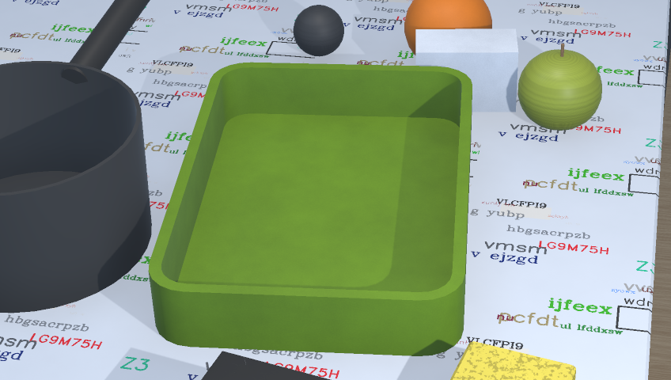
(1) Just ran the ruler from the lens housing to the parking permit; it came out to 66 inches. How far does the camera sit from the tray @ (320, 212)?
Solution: around 40.7 inches
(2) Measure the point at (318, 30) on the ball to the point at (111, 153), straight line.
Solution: around 9 inches
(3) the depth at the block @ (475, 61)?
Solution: around 44.1 inches
